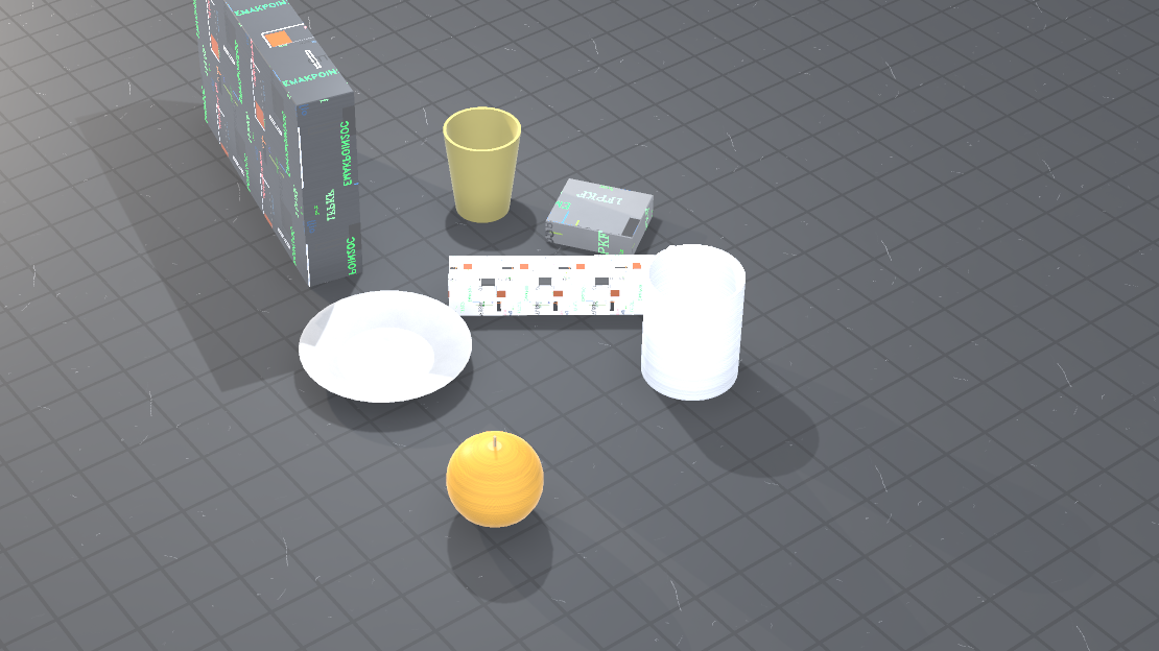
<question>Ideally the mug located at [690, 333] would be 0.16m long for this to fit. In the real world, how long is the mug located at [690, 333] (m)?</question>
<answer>~0.14m.</answer>
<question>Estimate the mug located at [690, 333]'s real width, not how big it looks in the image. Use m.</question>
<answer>~0.09m.</answer>
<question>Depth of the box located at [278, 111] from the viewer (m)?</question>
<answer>~2.05m.</answer>
